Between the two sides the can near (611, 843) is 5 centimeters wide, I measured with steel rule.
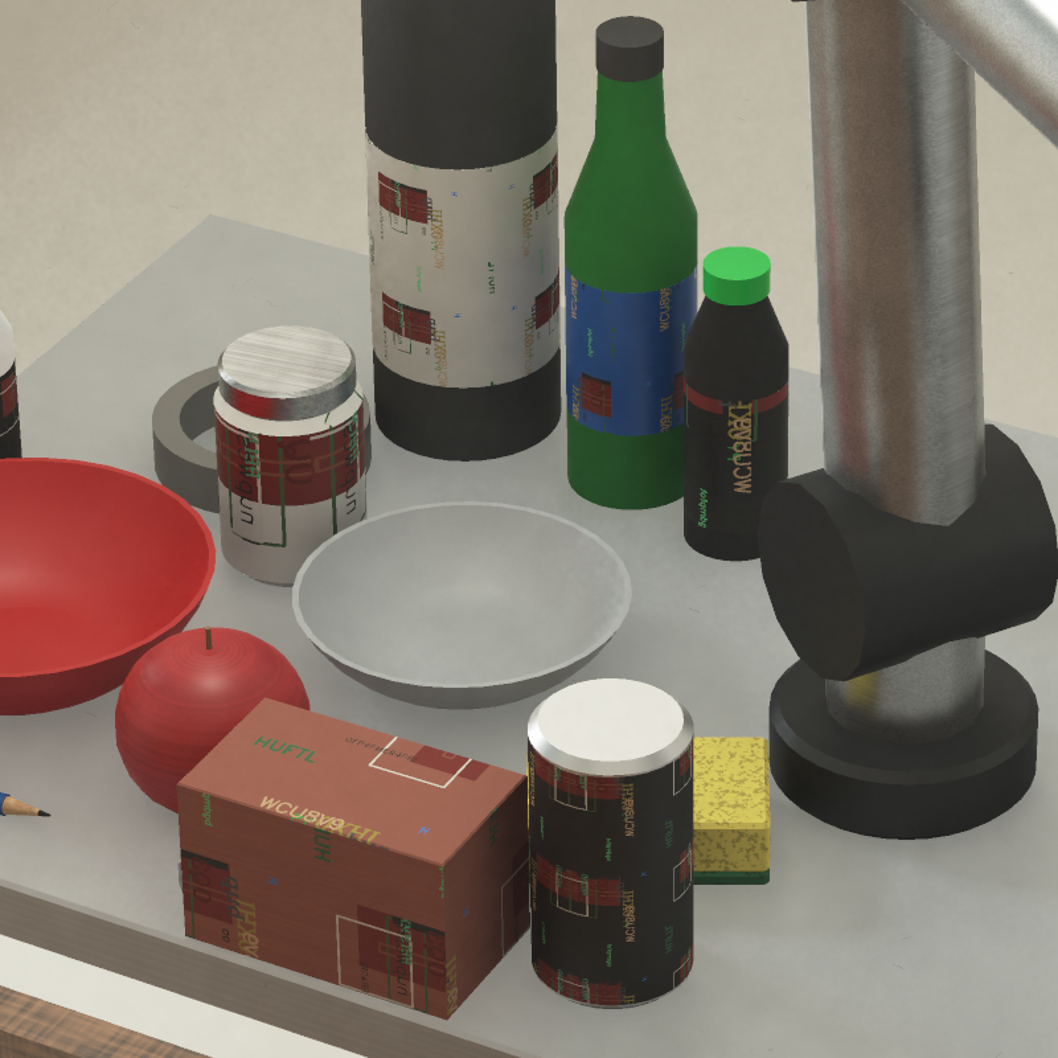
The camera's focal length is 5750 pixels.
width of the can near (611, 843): 5 centimeters.
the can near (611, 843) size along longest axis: 10 centimeters.
